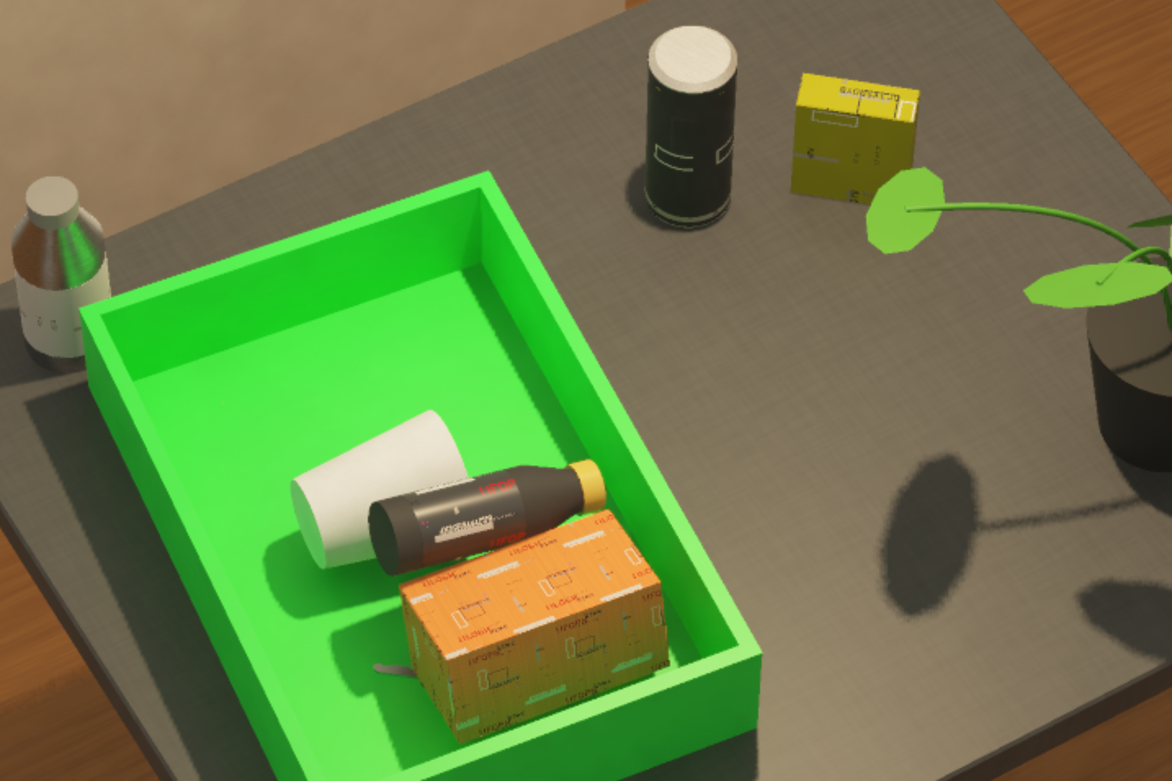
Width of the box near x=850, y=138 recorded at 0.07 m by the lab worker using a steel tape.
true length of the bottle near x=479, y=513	0.13 m
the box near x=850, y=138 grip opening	0.07 m
